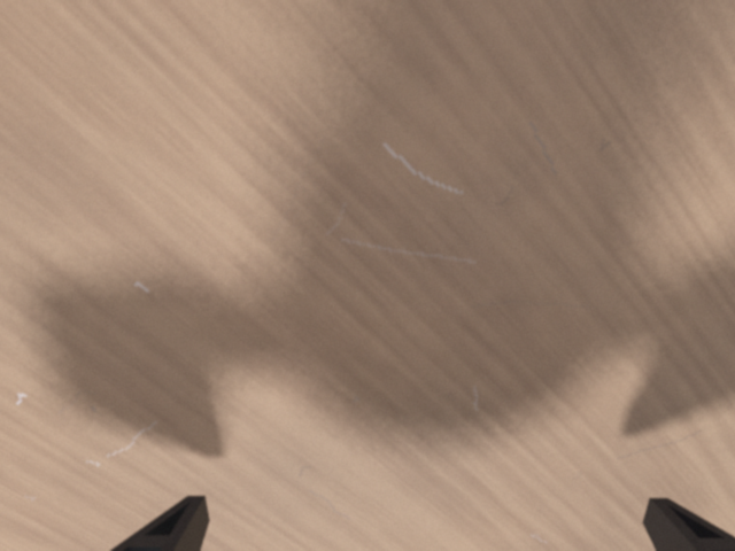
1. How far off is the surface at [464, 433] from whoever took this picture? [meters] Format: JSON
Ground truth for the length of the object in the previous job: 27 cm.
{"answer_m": 0.11}
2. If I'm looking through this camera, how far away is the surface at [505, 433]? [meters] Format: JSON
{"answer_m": 0.11}
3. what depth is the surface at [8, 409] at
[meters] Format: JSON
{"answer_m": 0.104}
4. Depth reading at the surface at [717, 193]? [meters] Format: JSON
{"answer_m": 0.089}
